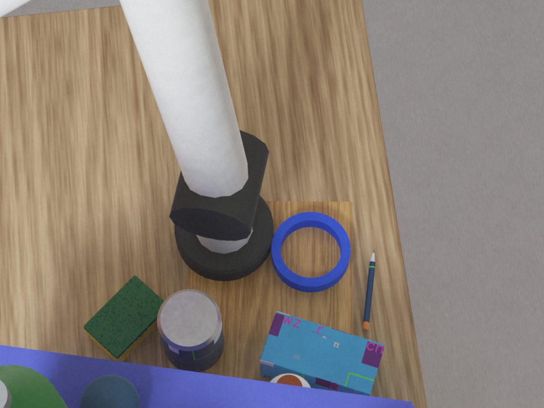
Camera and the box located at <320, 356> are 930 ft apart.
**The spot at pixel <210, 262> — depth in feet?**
5.3 ft

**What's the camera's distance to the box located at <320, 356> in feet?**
It looks closer to 5 ft, so I'd double-check that 930 ft.

